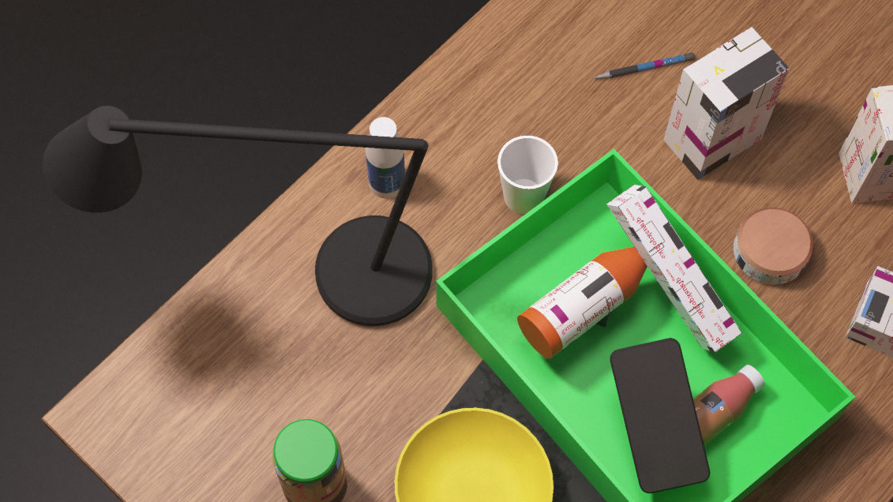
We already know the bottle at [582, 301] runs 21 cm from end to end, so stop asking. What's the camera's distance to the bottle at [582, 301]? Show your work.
Real size ≈ 21.0 cm, as given
Edges: (528, 341), (640, 256)
Apparent size = √((640 - 528)² + (341 - 256)²) = 141 px
Focal length ≈ 1520 px
Distance from the camera = focal length × real size / apparent size = 1520 × 21.0 / 141 = 226.4 cm
